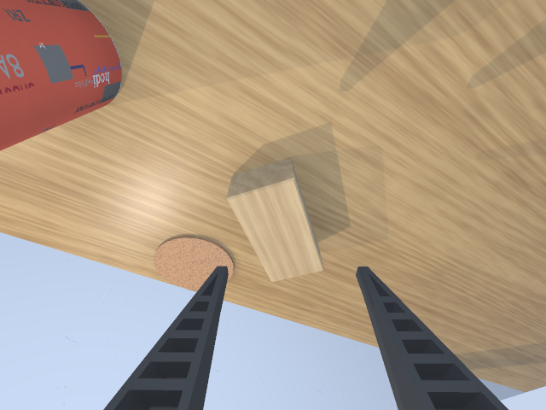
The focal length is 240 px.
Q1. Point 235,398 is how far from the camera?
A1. around 55 centimeters

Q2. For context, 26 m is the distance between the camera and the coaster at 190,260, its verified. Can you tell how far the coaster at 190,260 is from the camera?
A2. I think there's been a mix-up: it looks like 26 centimeters, not 26 m.

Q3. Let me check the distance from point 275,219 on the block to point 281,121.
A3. around 8 centimeters

